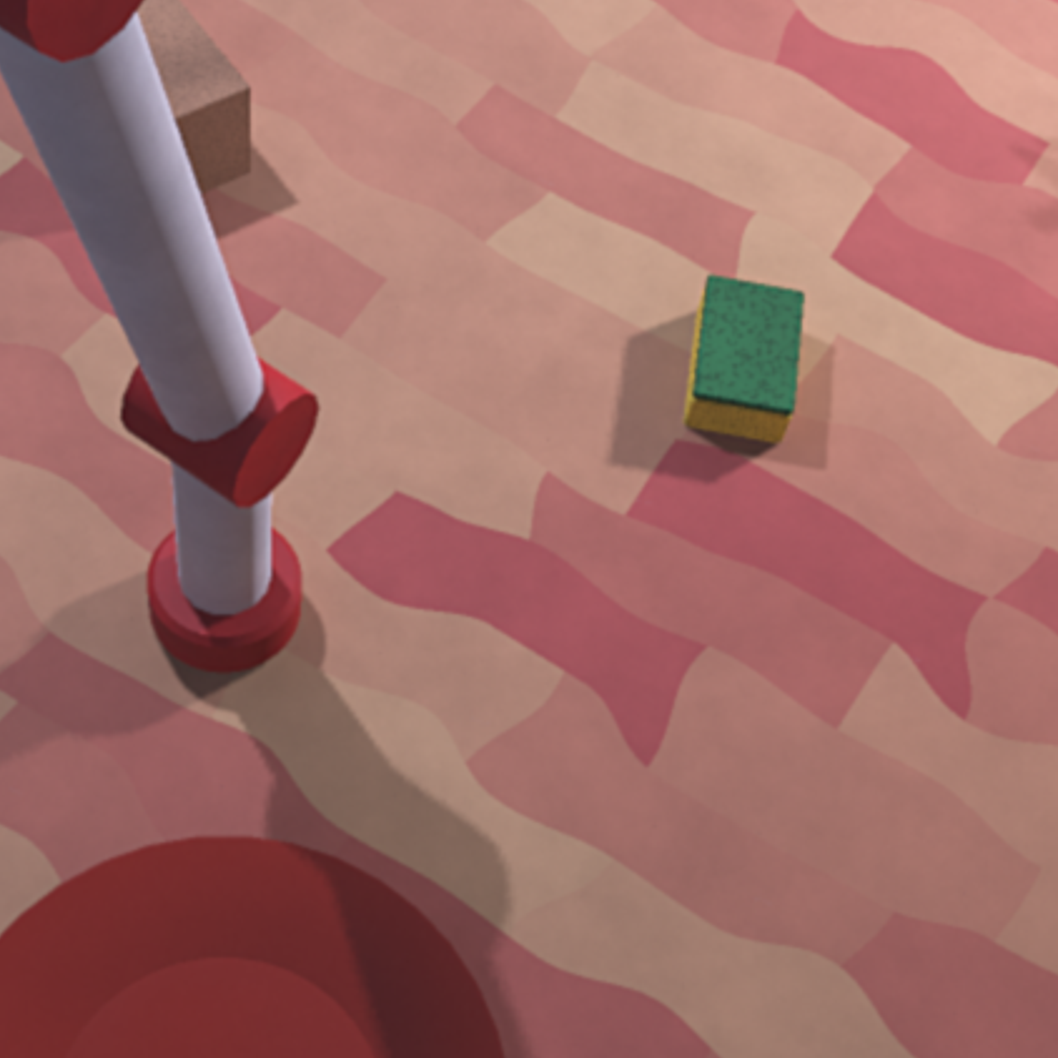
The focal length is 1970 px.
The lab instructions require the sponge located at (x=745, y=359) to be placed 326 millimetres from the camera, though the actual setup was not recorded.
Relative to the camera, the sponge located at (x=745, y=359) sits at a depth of 1096 millimetres.
